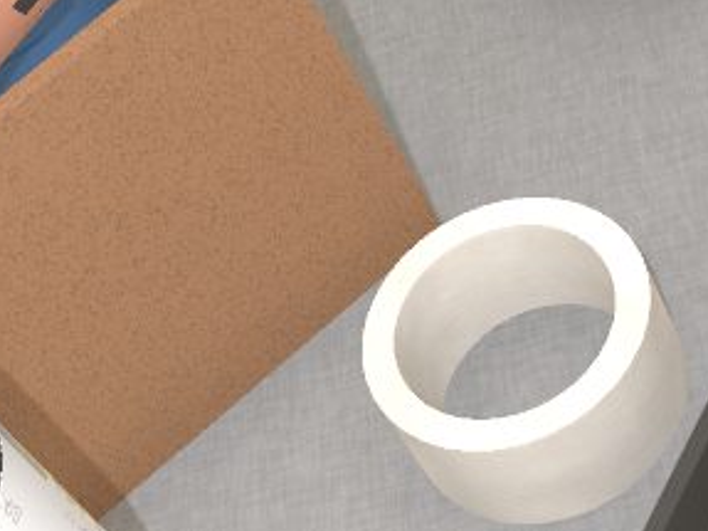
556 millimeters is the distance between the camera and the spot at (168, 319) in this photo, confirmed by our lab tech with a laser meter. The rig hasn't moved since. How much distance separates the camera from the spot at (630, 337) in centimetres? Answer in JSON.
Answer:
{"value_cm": 49.8}
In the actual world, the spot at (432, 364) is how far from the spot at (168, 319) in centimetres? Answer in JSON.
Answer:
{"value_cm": 7.9}
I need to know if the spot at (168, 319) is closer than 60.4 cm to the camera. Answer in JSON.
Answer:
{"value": true}
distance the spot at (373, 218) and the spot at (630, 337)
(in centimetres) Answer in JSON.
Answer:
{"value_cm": 11.2}
